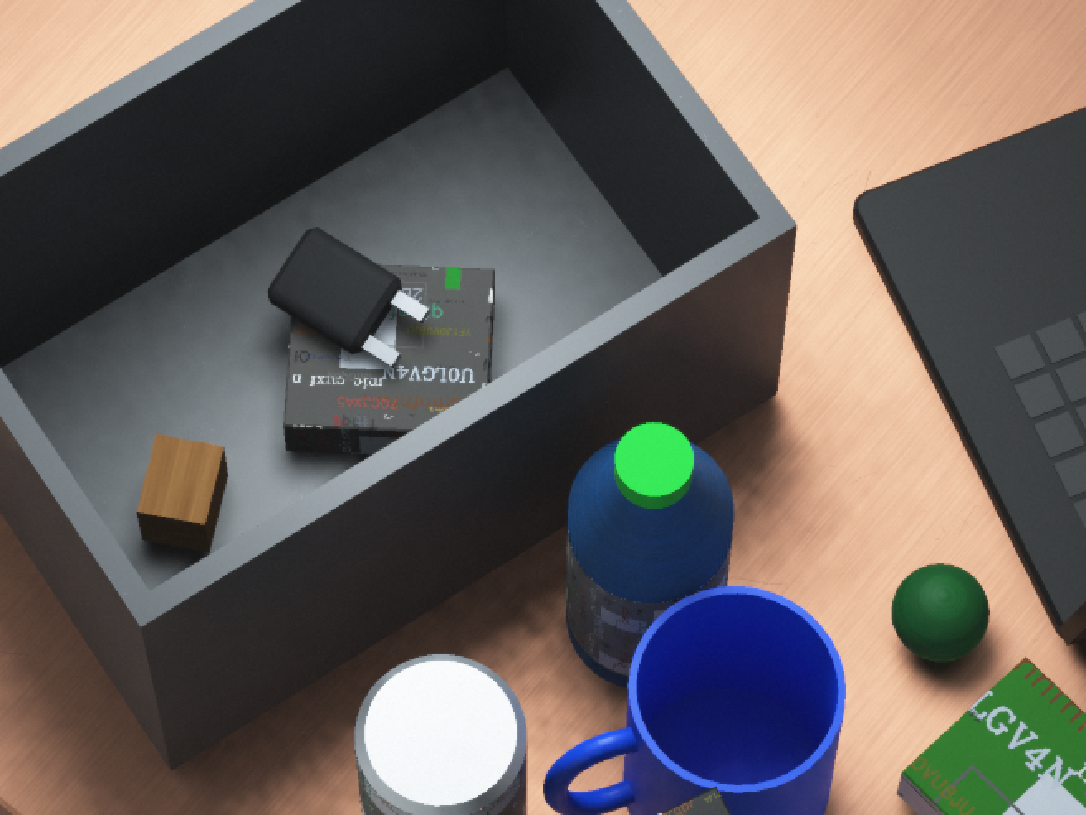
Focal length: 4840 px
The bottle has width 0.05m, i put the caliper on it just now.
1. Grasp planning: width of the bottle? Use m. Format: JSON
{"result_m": 0.05}
